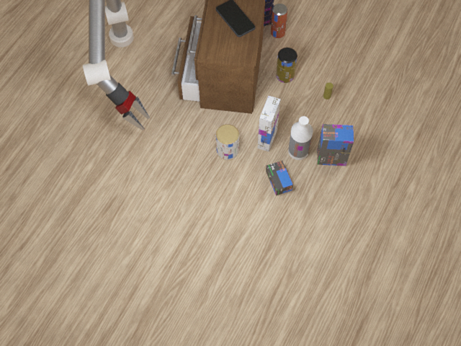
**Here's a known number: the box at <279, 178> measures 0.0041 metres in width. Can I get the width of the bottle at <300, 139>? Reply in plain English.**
Just about 0.06 metres.

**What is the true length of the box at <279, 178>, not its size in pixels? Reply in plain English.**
I'd put the box at <279, 178> at 0.1 metres.

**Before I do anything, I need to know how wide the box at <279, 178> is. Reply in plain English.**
It looks closer to 0.06 metres, so I'd double-check that 0.0041 metres.

